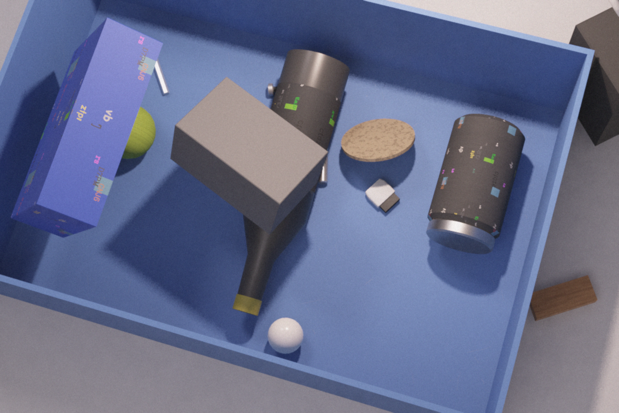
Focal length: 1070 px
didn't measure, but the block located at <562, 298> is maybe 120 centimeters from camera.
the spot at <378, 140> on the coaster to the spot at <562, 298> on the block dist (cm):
27
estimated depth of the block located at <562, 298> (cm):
119
